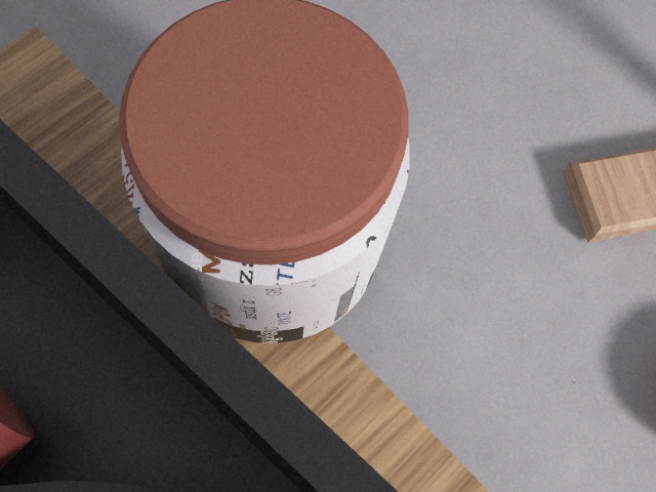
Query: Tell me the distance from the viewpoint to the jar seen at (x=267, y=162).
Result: 180 millimeters, roughly.
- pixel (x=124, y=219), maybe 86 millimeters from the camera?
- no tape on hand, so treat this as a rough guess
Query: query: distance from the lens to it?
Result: I'd say 274 millimeters.
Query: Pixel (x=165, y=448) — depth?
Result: About 244 millimeters from the camera.
